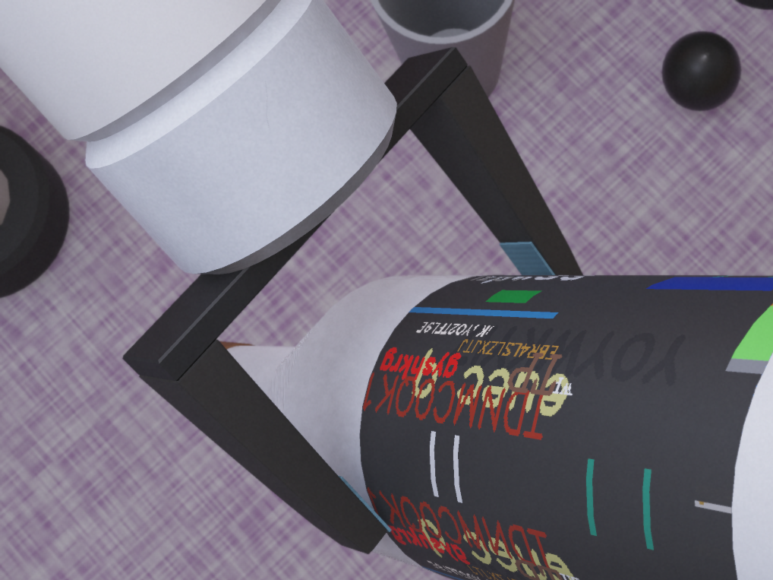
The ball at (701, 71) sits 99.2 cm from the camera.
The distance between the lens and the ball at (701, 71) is 99.2 cm.
